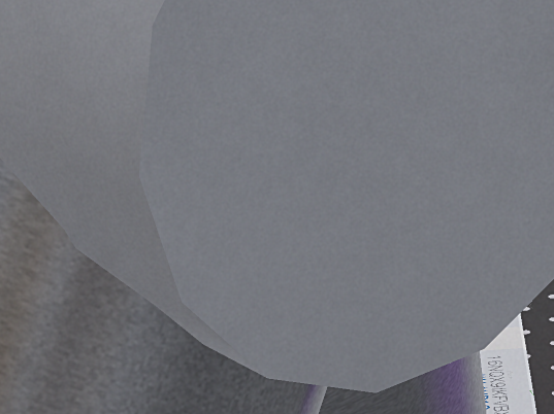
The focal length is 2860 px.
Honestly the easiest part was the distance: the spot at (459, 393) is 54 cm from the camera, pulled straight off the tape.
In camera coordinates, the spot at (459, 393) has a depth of 54 cm.
